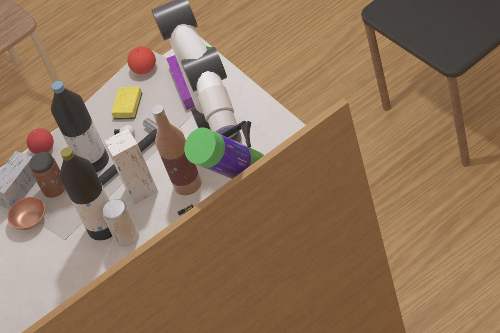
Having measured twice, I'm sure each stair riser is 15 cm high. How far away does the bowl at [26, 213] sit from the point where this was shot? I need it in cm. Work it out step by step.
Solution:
True size ≈ 9.8 cm
Edges: (7, 213), (44, 213)
Size in pixels = 44 − 7 = 37 px
Focal length ≈ 1390 px
Distance = focal length × true size ÷ size in pixels = 1390 × 9.8 ÷ 37 = 368.2 cm
